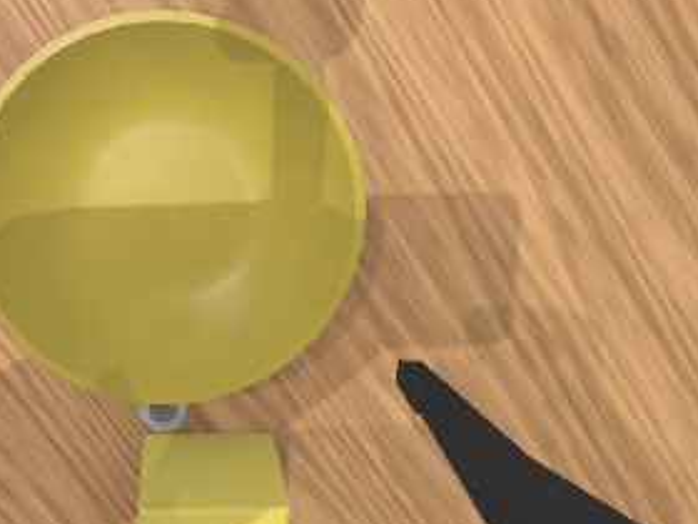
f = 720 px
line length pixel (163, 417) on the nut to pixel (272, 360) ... 57 mm.
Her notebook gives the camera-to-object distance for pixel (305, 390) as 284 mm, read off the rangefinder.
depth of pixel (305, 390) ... 284 mm.
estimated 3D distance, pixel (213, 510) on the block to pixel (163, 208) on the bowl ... 102 mm.
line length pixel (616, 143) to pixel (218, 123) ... 143 mm.
